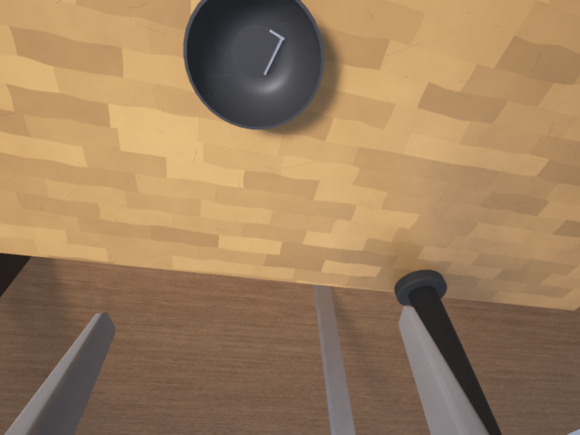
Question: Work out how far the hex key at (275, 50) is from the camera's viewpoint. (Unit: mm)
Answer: roughly 327 millimeters

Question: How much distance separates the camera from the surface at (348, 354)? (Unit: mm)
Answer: roughly 2344 millimeters

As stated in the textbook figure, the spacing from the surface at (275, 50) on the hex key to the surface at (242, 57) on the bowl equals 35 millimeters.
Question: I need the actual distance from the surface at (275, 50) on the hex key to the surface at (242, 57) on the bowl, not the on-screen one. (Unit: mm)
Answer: 35 millimeters

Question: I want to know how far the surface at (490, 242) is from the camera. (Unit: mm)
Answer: roughly 532 millimeters

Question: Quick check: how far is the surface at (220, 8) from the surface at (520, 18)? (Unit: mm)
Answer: roughly 294 millimeters

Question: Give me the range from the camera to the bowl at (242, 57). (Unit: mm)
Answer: roughly 332 millimeters

